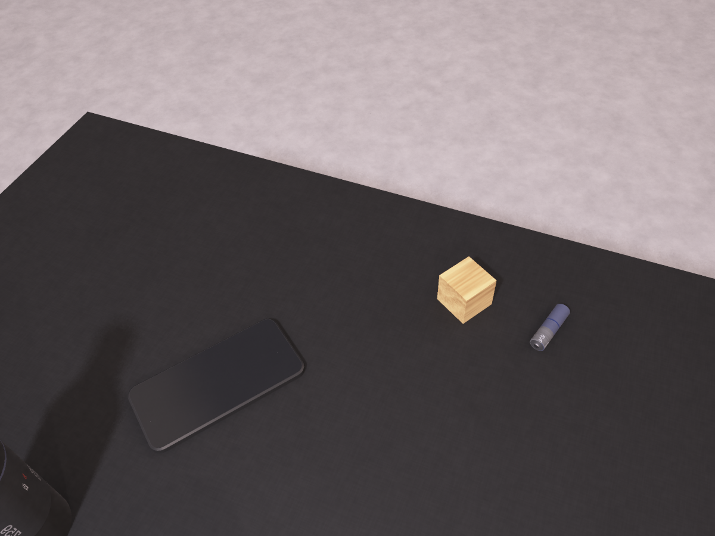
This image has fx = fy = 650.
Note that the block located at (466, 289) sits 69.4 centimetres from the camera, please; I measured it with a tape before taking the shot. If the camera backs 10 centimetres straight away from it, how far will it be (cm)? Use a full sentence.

That comes to 79.4 centimetres.

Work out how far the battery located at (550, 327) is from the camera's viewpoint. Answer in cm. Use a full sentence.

The battery located at (550, 327) has a depth from the camera of 69.2 centimetres.

